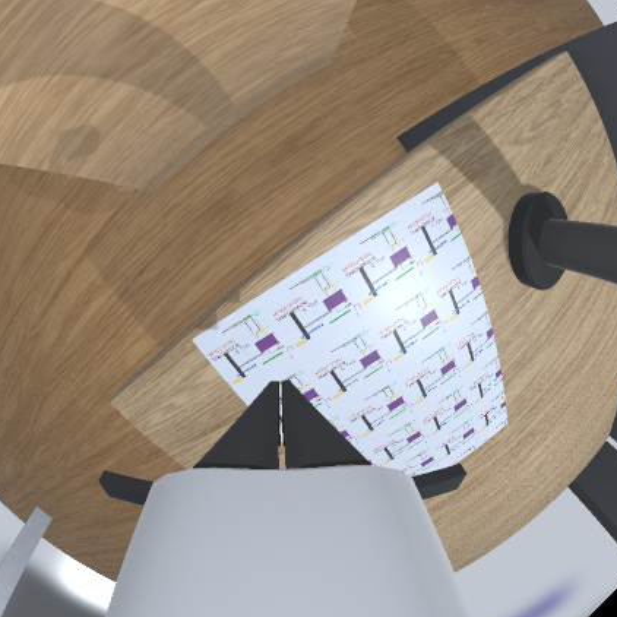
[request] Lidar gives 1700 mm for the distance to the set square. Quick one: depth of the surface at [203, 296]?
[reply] Measured from the camera, the surface at [203, 296] is 825 mm away.
